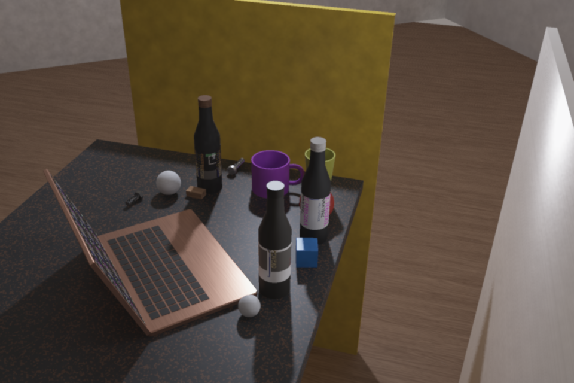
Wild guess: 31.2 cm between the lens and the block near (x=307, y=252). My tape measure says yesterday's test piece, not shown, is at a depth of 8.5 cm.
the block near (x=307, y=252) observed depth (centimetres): 121
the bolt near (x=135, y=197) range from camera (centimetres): 141
